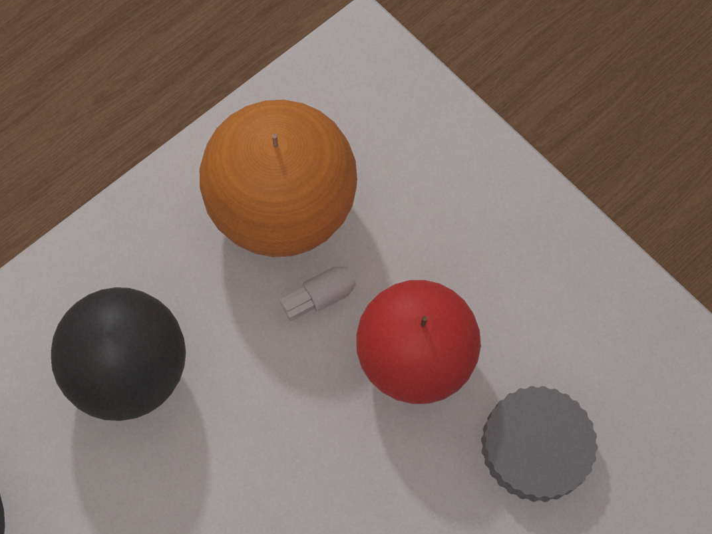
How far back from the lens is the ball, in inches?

approx. 20.1 in

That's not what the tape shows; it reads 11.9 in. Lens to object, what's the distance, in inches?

11.9 in

